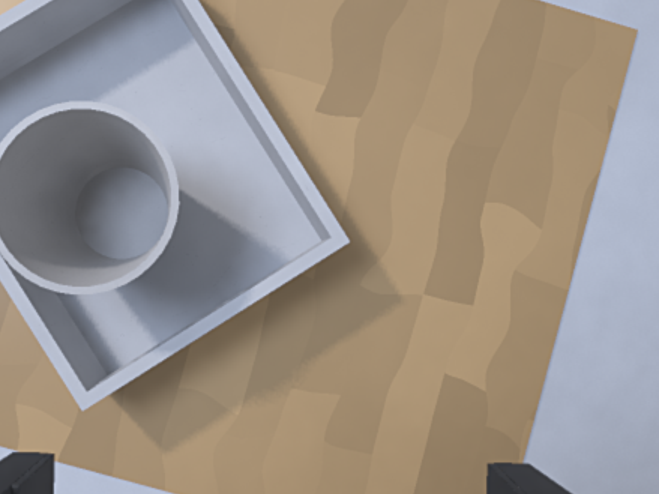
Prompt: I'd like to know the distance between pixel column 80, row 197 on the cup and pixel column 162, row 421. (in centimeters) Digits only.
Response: 12.2

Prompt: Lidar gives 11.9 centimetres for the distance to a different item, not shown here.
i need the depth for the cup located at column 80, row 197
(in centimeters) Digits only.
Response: 31.8

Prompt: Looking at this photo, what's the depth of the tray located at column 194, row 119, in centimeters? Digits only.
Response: 33

